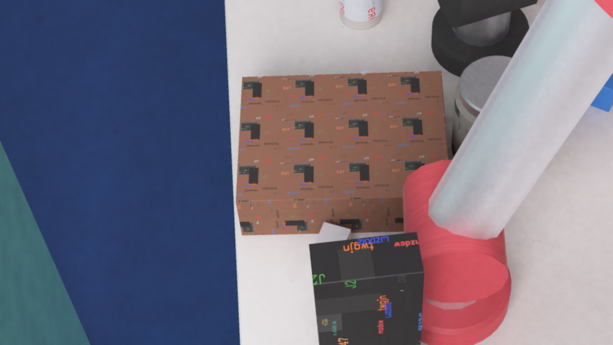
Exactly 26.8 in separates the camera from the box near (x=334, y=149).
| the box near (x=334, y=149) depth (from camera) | 26.8 in |
